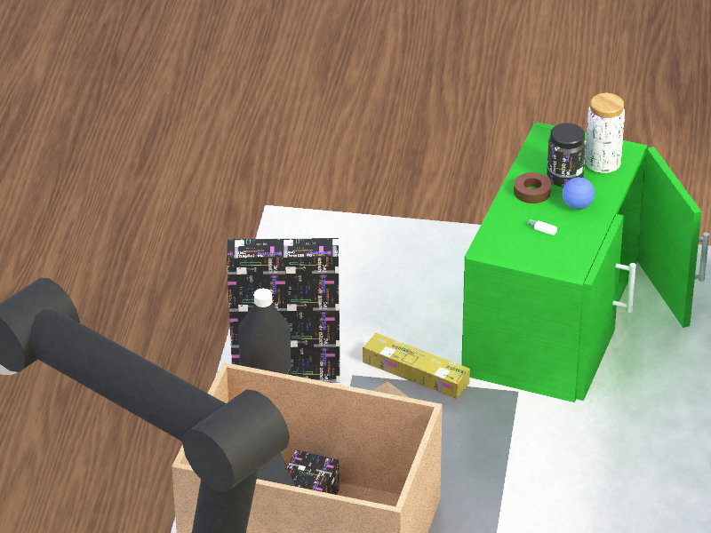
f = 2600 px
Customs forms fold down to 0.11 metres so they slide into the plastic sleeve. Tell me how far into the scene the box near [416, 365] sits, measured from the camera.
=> approximately 4.62 metres
